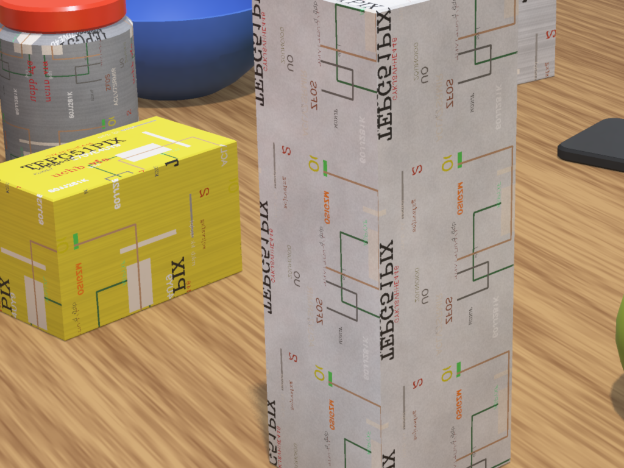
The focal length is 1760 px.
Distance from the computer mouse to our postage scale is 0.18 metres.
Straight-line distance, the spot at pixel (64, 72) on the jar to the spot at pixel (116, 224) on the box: 0.16 metres.
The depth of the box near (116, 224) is 0.84 metres.
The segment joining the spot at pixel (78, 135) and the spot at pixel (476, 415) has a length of 0.37 metres.
